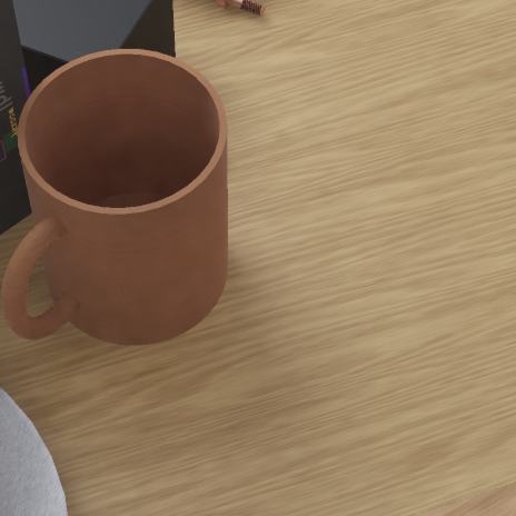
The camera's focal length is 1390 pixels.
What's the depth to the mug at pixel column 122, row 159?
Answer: 65.8 centimeters
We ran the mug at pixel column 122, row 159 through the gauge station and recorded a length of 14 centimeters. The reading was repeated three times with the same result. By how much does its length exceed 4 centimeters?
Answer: 10 centimeters
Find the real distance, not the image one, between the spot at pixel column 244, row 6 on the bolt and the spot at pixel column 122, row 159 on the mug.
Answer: 14.3 centimeters
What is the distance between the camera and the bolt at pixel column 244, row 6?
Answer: 77.4 centimeters
